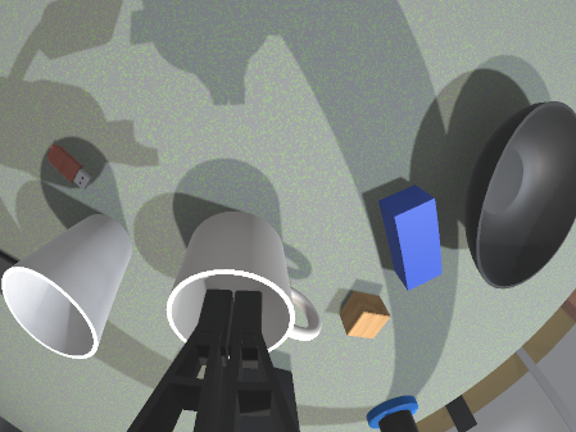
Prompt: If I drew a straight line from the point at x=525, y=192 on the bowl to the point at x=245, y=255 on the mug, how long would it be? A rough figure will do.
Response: 29 cm.

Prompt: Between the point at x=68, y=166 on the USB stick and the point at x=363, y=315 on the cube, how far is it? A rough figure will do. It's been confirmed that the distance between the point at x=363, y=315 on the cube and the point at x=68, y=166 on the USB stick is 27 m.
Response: 27 m can't be right. It looks like about 27 cm.

